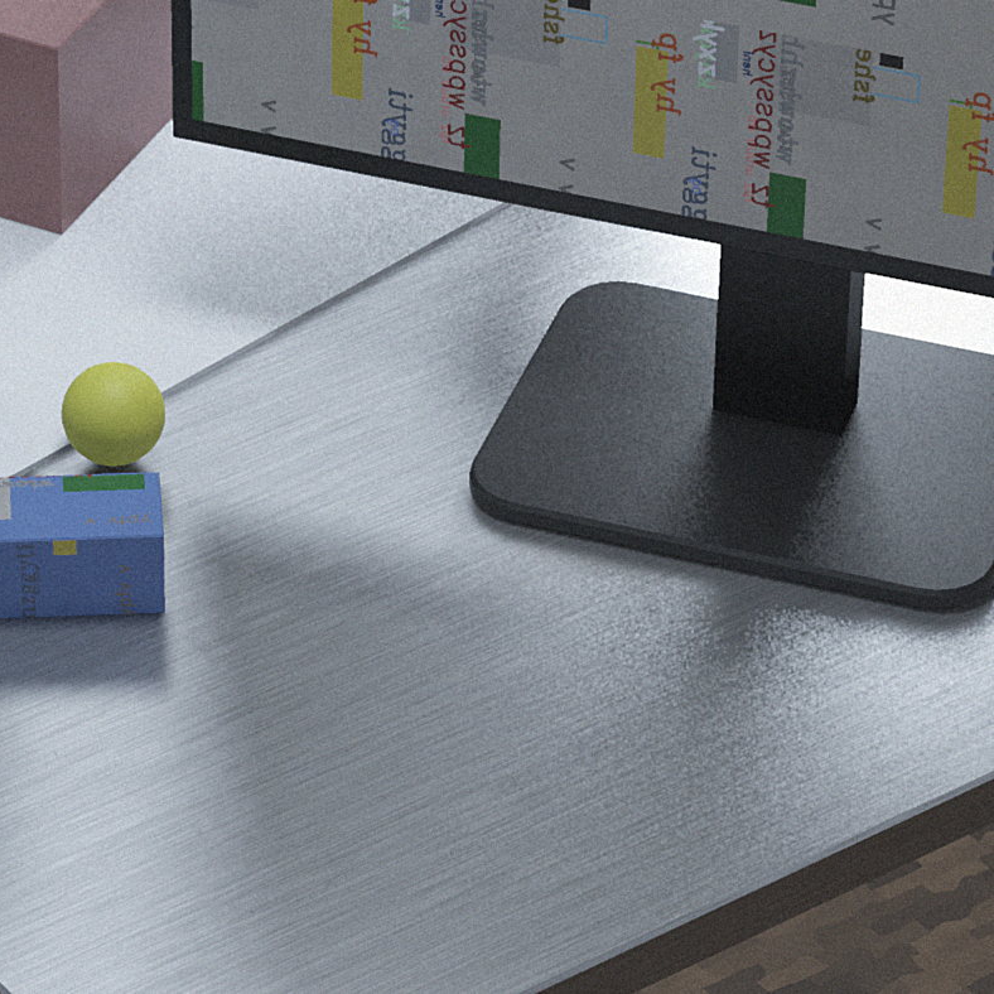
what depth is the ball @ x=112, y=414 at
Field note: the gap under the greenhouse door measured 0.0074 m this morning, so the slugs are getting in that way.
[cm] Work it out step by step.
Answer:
Actual size ≈ 4.2 cm
Edges: (62, 413), (164, 413)
Size in the image = 164 − 62 = 102 px
Focal length ≈ 6800 px
Distance from the camera = focal length × actual size ÷ size in the image = 6800 × 4.2 ÷ 102 = 280.0 cm
